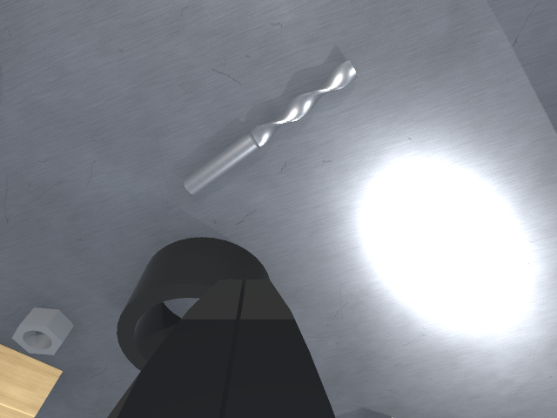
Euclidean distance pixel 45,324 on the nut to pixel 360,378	27cm
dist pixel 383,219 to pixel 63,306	25cm
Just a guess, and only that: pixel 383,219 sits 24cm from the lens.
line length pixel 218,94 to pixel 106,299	18cm
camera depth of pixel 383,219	23cm
